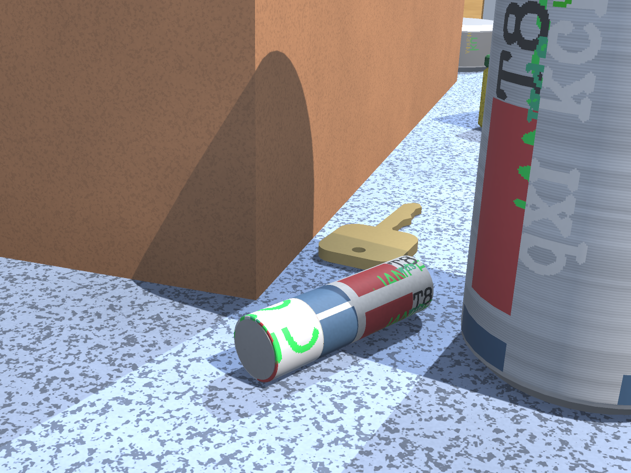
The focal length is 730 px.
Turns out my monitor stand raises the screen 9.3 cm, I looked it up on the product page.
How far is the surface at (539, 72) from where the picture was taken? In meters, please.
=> 0.127 m
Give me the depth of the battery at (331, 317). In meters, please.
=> 0.154 m
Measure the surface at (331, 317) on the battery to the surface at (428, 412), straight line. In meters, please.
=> 0.028 m
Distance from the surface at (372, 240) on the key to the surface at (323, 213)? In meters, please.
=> 0.024 m
